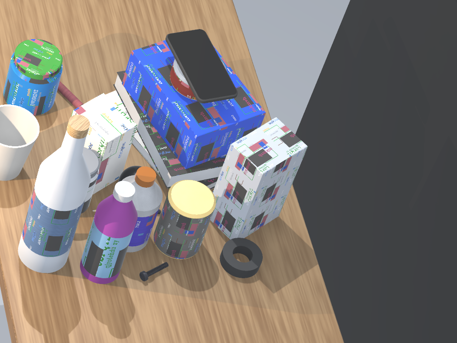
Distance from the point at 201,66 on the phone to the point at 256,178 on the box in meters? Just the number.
0.22
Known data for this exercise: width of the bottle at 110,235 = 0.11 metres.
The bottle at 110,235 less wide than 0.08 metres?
no
